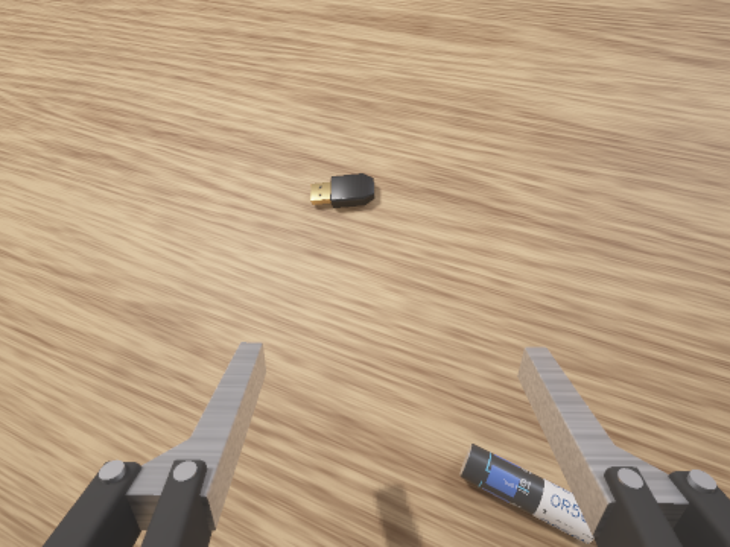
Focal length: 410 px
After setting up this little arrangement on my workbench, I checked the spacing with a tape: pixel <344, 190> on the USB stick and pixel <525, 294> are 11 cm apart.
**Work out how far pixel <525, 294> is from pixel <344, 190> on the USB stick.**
11 cm

